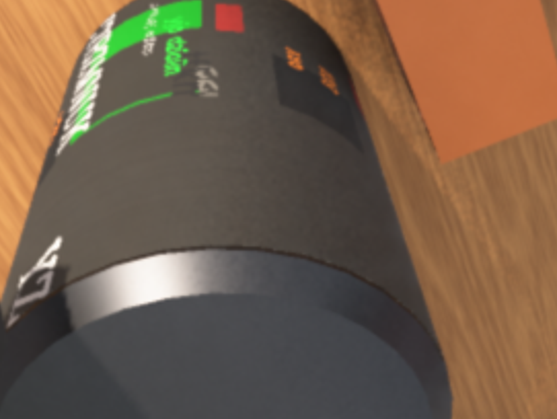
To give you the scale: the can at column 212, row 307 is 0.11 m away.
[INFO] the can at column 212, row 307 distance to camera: 0.11 m
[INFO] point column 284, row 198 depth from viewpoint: 0.12 m
